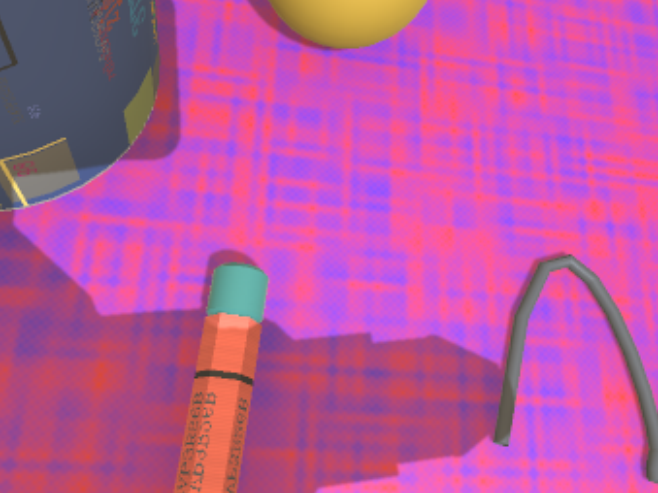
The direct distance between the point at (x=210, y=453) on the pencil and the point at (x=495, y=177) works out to 89 mm.
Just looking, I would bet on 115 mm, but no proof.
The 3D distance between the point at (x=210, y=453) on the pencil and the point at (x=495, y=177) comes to 89 mm.
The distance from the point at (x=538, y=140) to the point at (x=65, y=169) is 107 mm.
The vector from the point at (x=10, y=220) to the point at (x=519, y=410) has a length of 109 mm.
